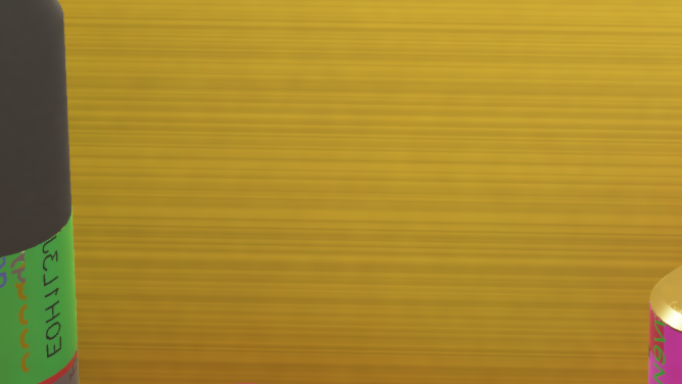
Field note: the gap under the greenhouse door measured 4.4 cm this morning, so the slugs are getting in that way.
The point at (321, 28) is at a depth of 194 cm.
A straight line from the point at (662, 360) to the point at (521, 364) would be 16 cm long.
